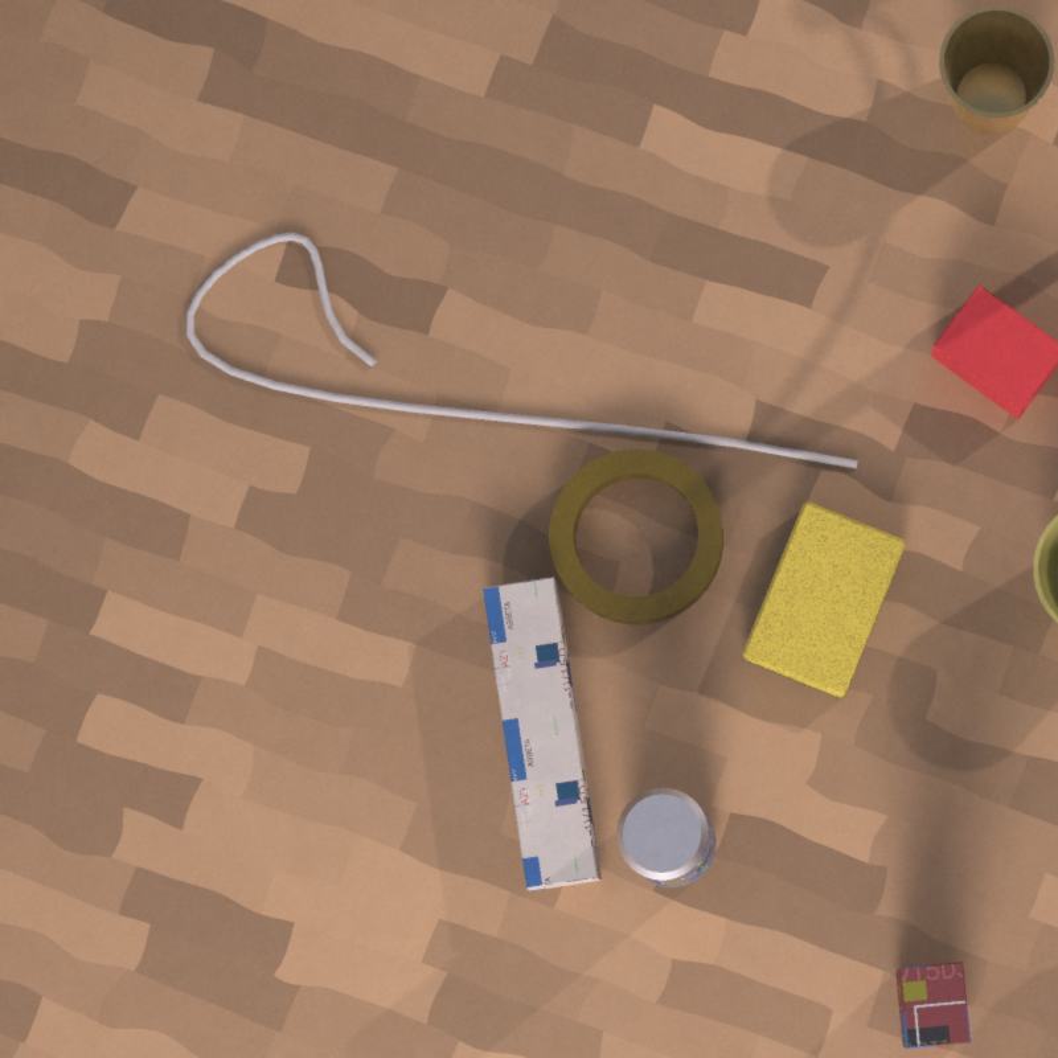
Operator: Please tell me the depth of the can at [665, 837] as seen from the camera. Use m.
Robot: 2.24
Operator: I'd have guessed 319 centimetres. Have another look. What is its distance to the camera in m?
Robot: 2.24
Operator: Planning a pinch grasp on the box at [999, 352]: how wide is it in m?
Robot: 0.07
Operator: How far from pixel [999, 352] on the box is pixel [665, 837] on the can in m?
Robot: 0.37
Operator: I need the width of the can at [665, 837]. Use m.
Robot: 0.06
